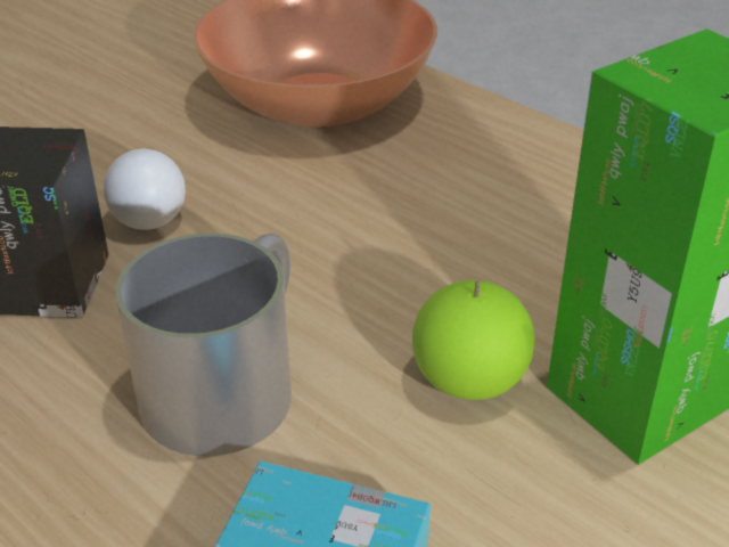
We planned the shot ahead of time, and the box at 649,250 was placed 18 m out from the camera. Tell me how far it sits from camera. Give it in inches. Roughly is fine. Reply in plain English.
Roughly 18 in. The 18 m figure must have the wrong number or unit.
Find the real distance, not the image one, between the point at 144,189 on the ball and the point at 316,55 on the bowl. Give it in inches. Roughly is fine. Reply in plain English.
I'd say 10 in.
